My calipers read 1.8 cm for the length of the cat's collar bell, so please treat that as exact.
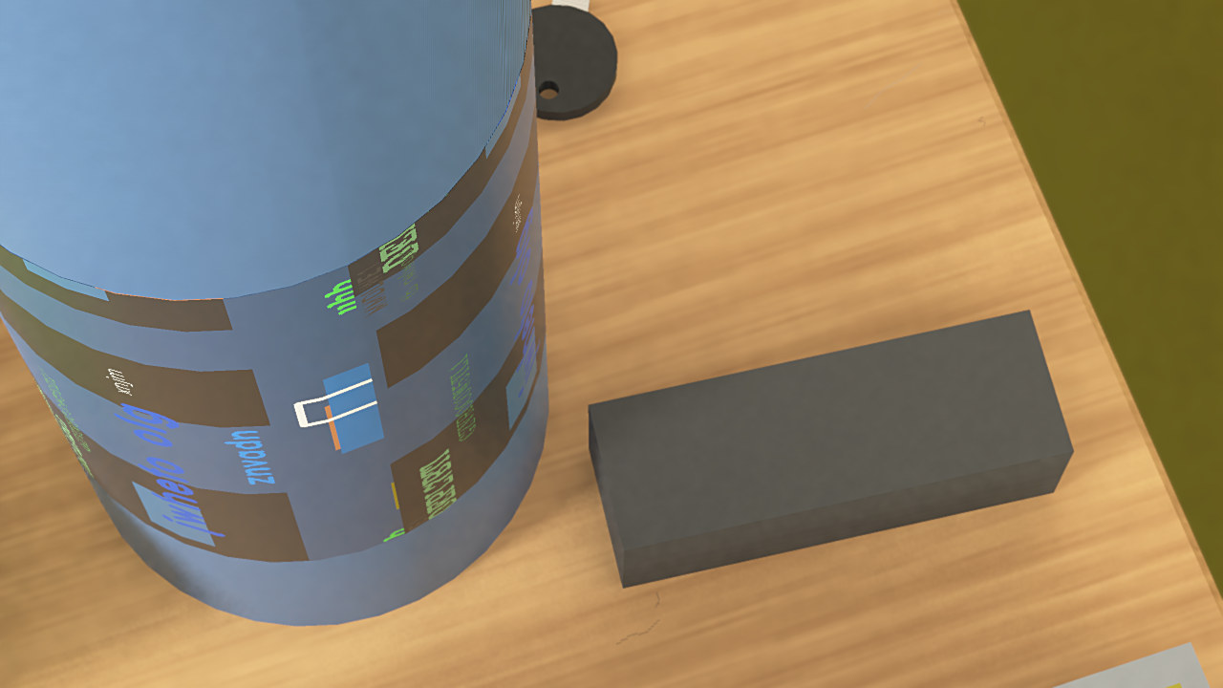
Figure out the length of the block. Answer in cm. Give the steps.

Distance from the camera ~ 48.6 cm
Opposite edges: (601, 497), (1055, 396)
Size in the image = sqrt((1055 - 601)**2 + (497 - 396)**2) = 465 px
Focal length ~ 2710 px
Actual size = distance from the camera * size in the image / focal length = 48.6 * 465 / 2710 = 8.3 cm
